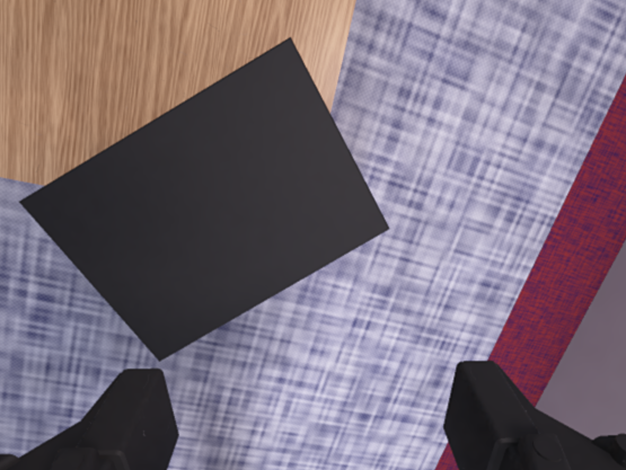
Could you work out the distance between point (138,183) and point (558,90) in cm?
Straight line: 28.3 centimetres.

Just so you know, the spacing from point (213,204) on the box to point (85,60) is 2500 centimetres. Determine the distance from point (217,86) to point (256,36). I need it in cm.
I'd say 8.3 centimetres.

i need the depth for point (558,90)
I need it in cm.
I'd estimate 25.7 centimetres.

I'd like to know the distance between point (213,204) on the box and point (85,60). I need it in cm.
2500 centimetres can't be right. It looks like about 13.2 centimetres.

